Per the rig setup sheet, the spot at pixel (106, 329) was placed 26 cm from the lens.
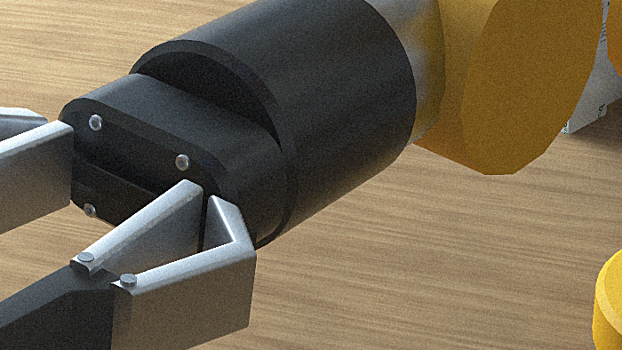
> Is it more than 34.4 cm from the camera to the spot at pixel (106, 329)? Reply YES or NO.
NO
